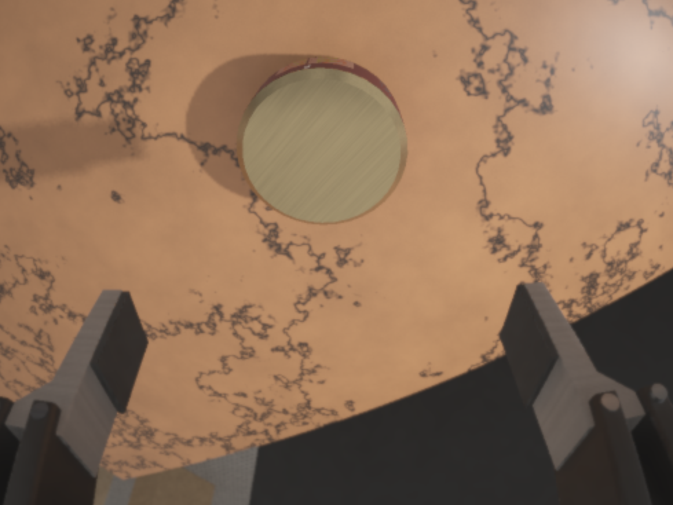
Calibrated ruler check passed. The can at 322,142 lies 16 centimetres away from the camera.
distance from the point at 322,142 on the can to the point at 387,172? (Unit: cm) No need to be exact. Around 3 centimetres.
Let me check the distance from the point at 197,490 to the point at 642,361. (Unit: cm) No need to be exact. Around 194 centimetres.
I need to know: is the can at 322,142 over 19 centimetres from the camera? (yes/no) No.
